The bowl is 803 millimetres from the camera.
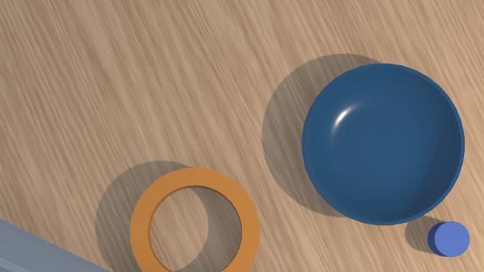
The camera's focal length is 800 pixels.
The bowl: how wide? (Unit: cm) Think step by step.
Depth = 80.3 cm (your figure)
Edges: (302, 144), (464, 144)
Size in the image = 464 − 302 = 162 px
Actual size = depth × size in the image ÷ focal length = 80.3 × 162 ÷ 800 = 16.3 cm
